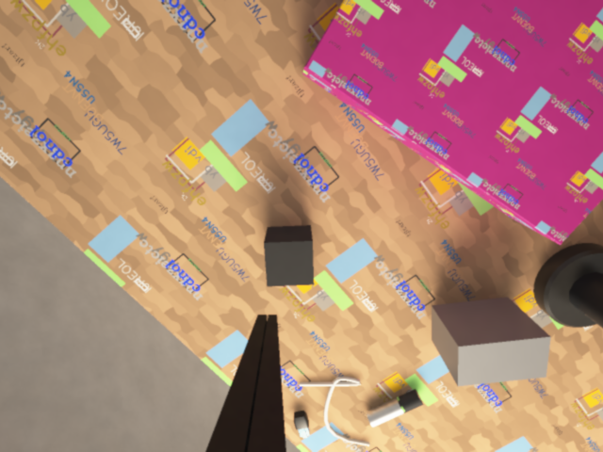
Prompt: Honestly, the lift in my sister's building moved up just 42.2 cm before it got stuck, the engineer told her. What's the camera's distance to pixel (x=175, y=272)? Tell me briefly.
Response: 38 cm, roughly.

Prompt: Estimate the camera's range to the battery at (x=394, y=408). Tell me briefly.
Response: 42.2 cm from the camera.

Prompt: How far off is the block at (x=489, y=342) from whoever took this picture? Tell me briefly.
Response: 33.1 cm.

